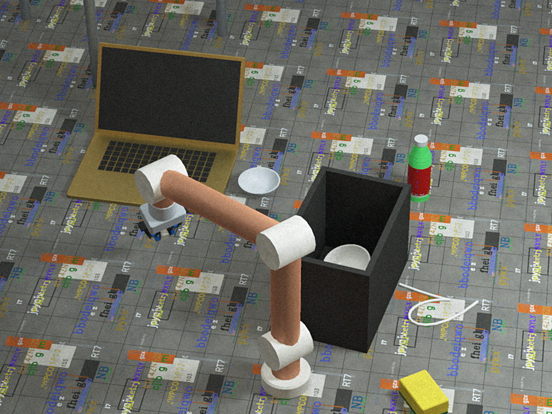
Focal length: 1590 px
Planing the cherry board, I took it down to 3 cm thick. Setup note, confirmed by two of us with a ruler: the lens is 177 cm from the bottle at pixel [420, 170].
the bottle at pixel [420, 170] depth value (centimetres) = 177
